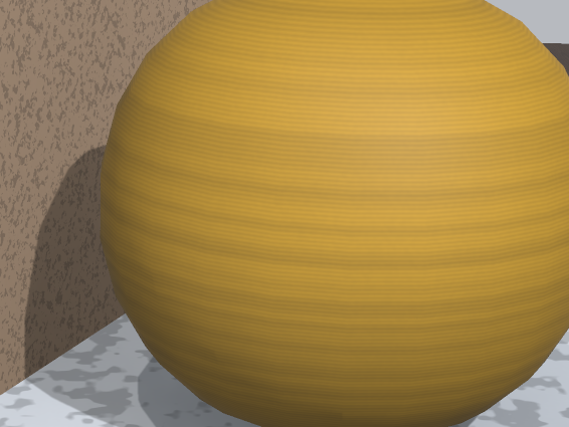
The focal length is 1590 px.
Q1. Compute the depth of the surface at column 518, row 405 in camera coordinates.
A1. ~25.4 cm

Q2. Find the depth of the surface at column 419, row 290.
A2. ~20.4 cm

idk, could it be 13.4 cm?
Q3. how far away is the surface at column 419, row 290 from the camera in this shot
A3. ~20.4 cm

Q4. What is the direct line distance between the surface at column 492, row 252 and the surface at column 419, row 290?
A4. ~1.1 cm

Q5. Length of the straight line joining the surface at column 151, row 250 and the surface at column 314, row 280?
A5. ~2.5 cm

